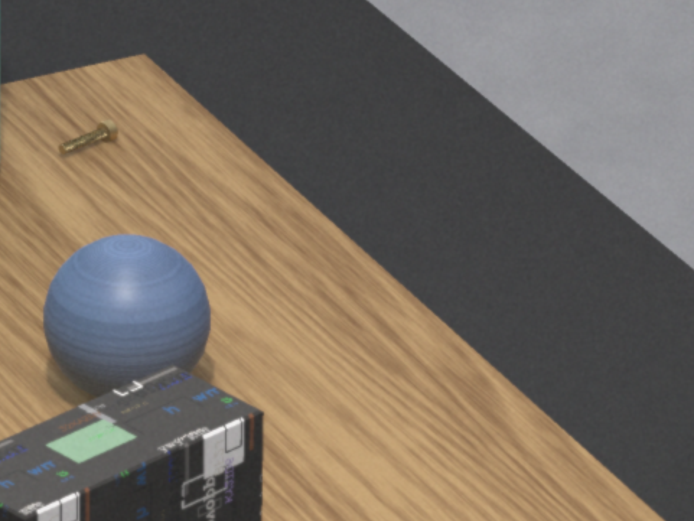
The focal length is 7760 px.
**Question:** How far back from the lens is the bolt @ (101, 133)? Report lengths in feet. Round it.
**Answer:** About 9 ft

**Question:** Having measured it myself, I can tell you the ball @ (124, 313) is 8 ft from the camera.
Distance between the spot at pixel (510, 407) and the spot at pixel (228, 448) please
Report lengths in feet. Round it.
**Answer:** About 1 ft

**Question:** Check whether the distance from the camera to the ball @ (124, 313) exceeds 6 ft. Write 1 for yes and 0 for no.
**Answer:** 1

